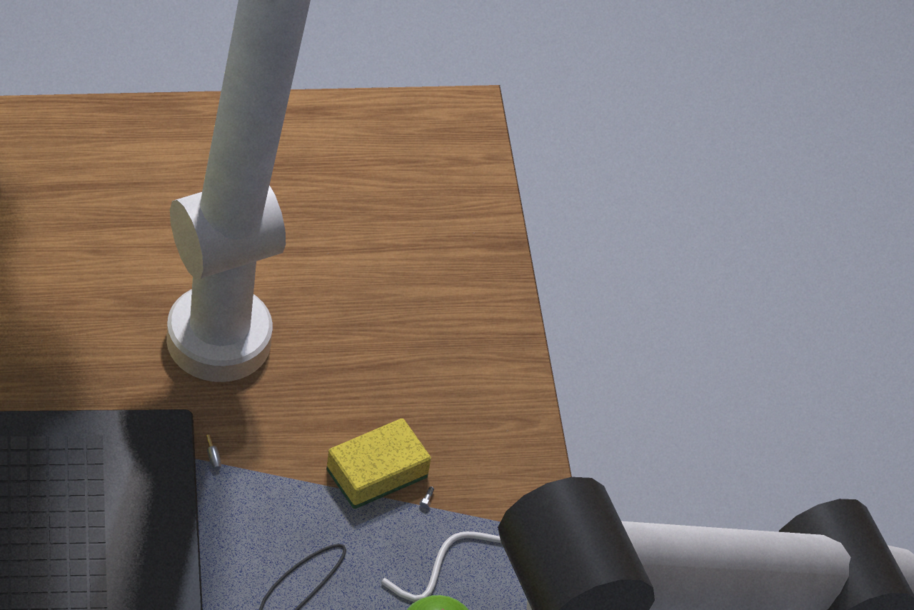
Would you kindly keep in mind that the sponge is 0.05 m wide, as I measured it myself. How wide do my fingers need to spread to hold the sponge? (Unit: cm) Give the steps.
Physical size = 5.0 cm (as stated)
Answer: 5.0 cm
